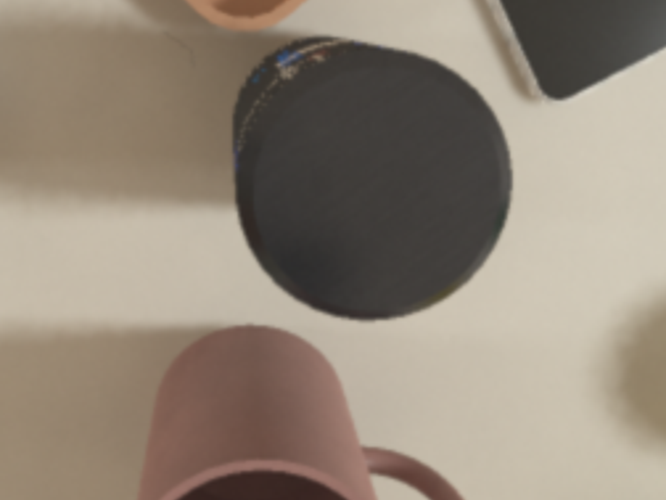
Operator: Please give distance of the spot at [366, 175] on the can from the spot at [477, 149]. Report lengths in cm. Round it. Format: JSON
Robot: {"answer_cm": 3}
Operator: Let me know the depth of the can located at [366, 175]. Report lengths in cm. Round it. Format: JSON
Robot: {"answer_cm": 19}
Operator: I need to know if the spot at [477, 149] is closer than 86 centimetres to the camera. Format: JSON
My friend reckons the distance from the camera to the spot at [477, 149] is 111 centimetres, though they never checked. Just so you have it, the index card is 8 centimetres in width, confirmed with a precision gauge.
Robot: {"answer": true}
